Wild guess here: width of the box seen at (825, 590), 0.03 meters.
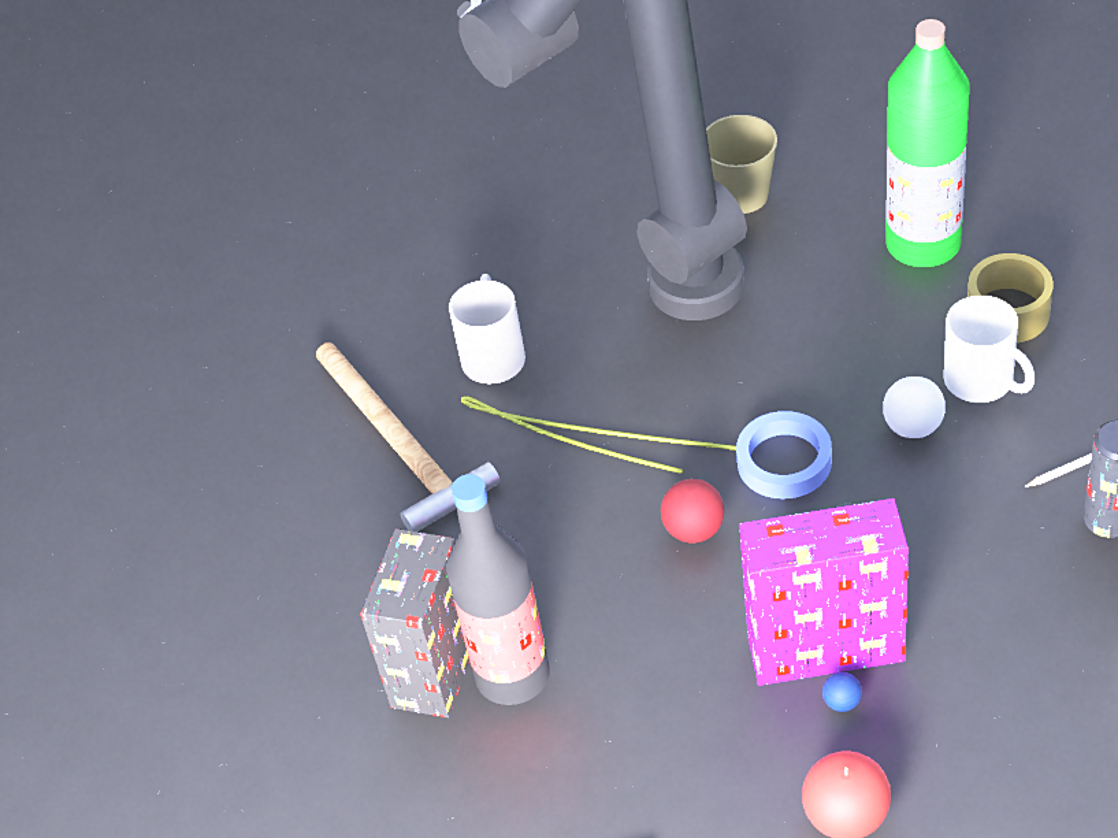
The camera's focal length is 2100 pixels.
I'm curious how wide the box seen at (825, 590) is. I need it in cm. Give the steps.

Depth: about 198.2 cm
Endpoints: (746, 604), (906, 578)
Size in the image = sqrt((906 - 746)^2 + (604 - 578)^2) = 162 px
Real size = depth * size in the image / focal length = 198.2 * 162 / 2100 = 15.3 cm
